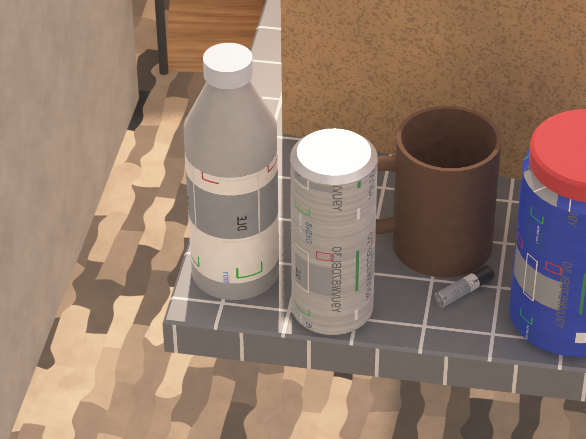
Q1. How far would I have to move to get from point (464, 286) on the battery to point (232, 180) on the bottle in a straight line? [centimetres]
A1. 17.6 centimeters

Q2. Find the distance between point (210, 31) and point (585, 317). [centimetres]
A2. 160.3 centimeters

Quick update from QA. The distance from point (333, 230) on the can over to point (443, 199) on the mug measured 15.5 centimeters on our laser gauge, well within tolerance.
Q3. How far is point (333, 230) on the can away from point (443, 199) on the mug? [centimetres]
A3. 15.5 centimeters

